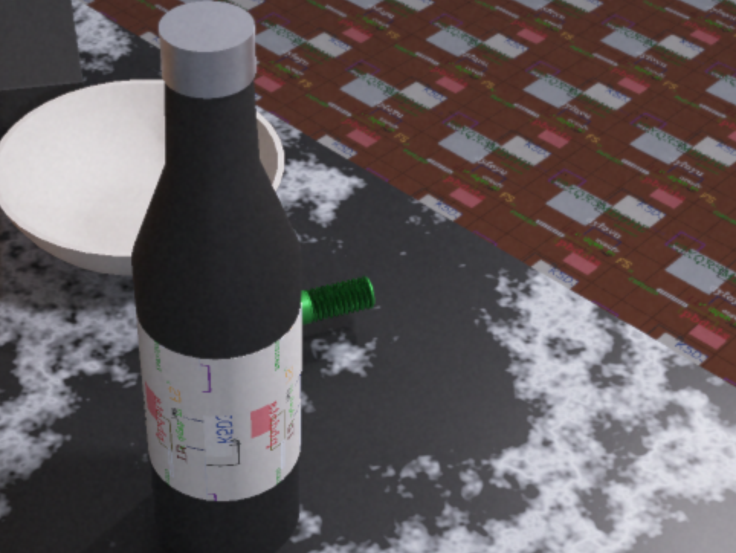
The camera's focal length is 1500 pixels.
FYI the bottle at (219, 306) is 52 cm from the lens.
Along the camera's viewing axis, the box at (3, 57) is 85 cm out.
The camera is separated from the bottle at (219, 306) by 52 cm.
